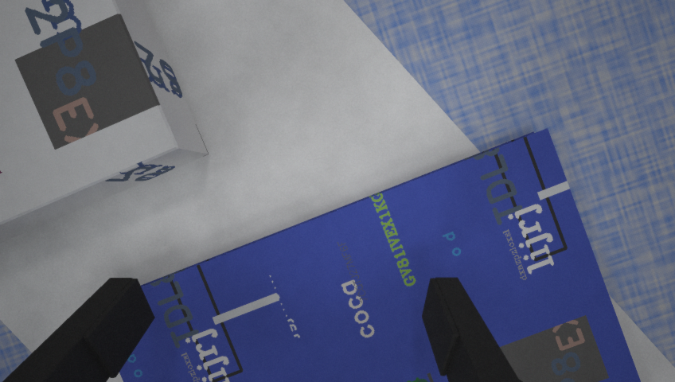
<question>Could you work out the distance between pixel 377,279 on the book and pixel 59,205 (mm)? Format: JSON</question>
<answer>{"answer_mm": 144}</answer>
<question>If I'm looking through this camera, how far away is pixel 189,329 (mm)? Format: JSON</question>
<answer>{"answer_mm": 130}</answer>
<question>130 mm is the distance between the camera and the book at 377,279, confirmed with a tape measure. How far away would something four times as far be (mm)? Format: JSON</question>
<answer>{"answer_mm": 520}</answer>
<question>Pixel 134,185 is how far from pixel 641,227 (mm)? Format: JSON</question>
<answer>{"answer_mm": 254}</answer>
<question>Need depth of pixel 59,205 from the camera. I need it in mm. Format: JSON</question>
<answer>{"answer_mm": 122}</answer>
